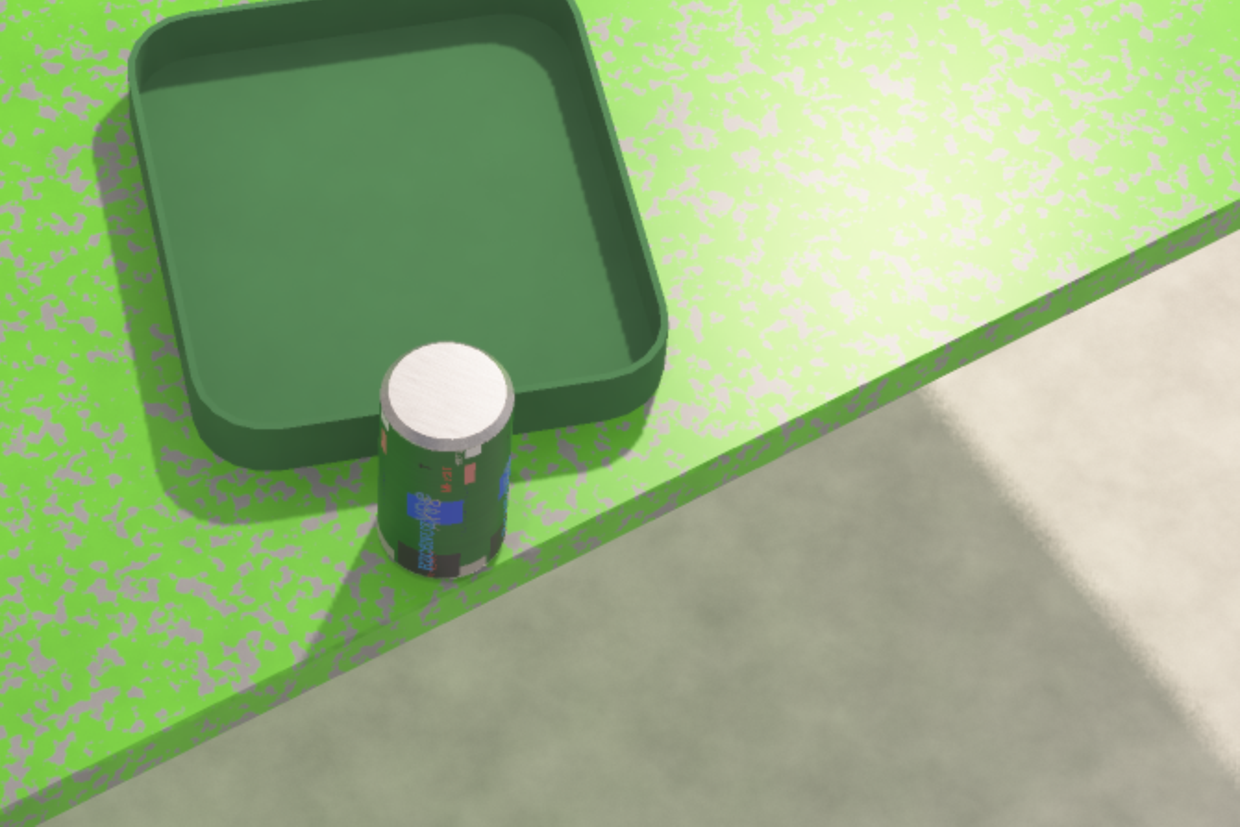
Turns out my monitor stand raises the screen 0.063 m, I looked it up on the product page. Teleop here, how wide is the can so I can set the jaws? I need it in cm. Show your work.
Depth ≈ 222.0 cm
Opposite edges: (378, 458), (509, 462)
Size in the image = √((509 - 378)² + (462 - 458)²) = 131 px
Focal length ≈ 4490 px
Real size = depth × size in the image / focal length = 222.0 × 131 / 4490 = 6.5 cm
